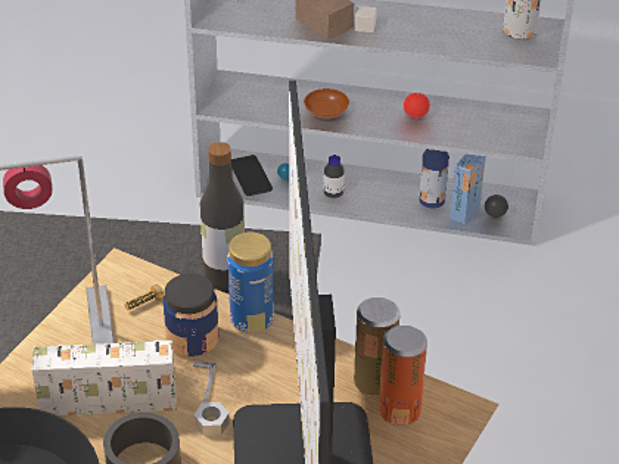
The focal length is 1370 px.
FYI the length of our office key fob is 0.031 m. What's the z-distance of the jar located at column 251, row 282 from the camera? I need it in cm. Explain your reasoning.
True size: about 5.8 cm
Opposite edges: (228, 283), (272, 281)
Size in the image = sqrt((272 - 228)^2 + (283 - 281)^2) = 44 px
Distance = focal length * true size / size in the image = 1370 * 5.8 / 44 = 180.6 cm
